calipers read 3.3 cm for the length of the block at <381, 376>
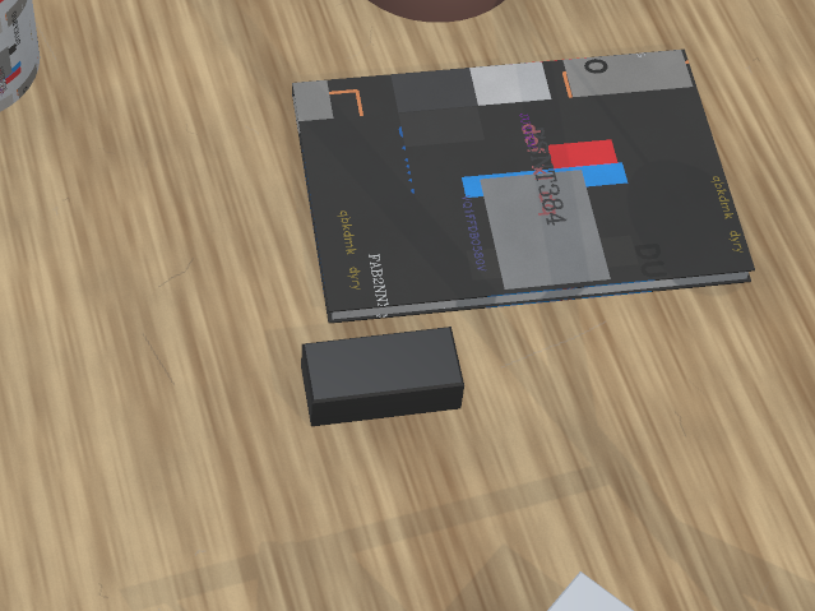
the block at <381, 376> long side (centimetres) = 3.3
